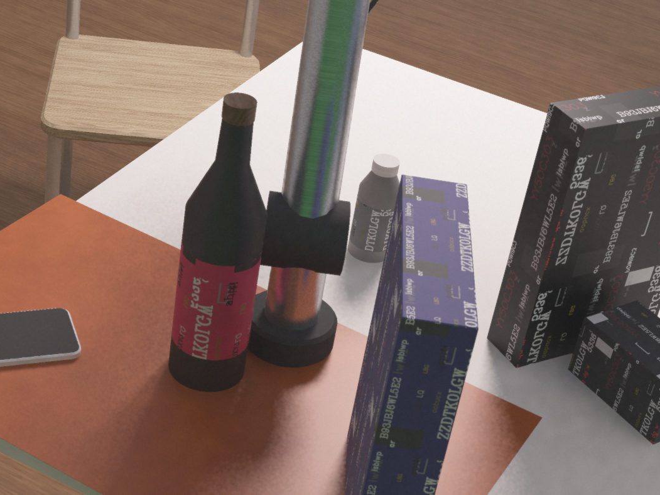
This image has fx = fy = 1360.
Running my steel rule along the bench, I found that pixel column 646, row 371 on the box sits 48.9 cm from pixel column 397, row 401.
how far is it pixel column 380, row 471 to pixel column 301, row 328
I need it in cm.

39

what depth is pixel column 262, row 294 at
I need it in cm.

162.4

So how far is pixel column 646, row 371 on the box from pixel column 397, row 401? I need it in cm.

48.9

